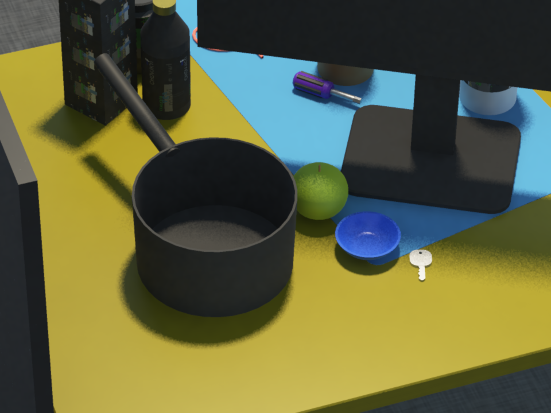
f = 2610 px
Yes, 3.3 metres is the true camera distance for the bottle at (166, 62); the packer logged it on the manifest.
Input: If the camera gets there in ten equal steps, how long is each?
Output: 0.33 metres
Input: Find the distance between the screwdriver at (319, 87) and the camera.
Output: 3.39 metres
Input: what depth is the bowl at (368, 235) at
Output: 3.21 metres
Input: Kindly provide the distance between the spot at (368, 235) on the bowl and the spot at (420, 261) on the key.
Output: 0.08 metres
